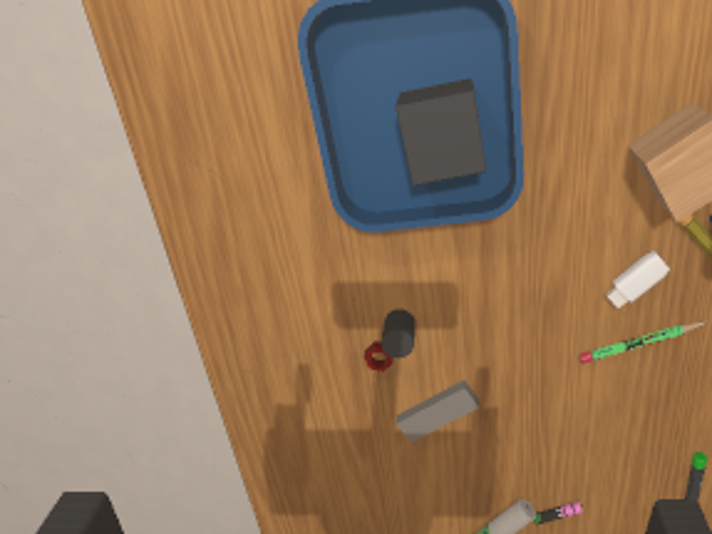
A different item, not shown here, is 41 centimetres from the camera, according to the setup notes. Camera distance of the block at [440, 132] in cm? 36.4 centimetres
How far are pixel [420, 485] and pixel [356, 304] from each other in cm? 18.2 centimetres
